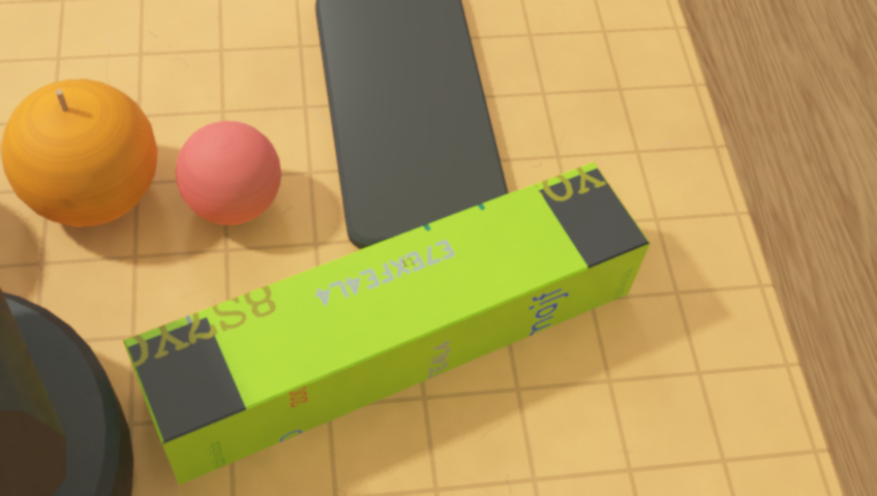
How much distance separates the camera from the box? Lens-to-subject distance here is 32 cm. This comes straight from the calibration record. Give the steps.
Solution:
Depth = 32.0 cm (given)
Answer: 32.0 cm
